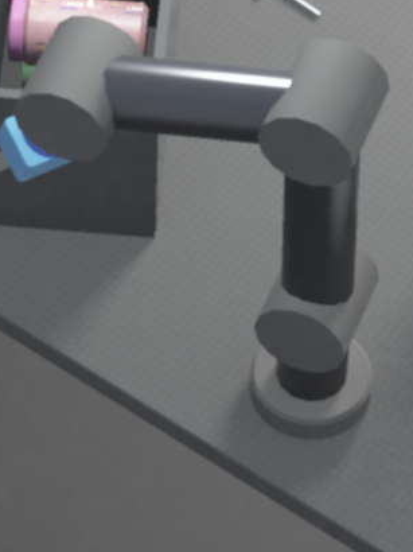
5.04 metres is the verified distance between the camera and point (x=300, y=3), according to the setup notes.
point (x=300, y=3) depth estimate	5.04 metres
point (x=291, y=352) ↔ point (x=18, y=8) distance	0.51 metres
